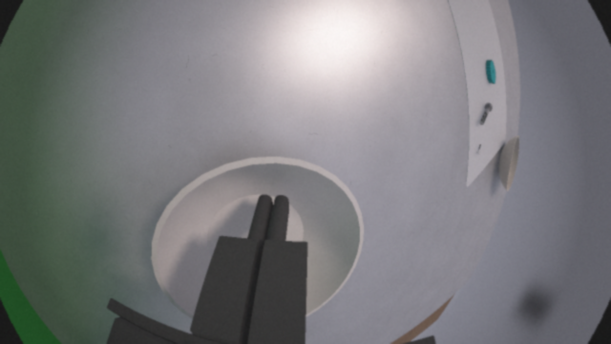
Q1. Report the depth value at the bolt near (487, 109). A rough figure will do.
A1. 9 inches

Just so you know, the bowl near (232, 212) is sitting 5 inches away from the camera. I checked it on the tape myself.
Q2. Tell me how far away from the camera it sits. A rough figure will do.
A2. 5 inches

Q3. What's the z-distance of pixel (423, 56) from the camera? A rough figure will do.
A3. 7 inches

